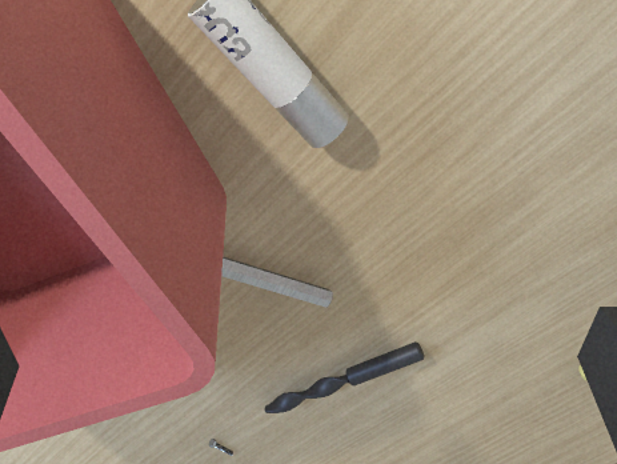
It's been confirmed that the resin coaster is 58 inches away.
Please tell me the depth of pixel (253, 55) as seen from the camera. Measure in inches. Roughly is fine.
approx. 7 inches

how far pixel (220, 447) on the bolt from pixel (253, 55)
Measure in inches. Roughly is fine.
approx. 10 inches

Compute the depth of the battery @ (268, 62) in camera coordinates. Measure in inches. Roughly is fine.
approx. 7 inches

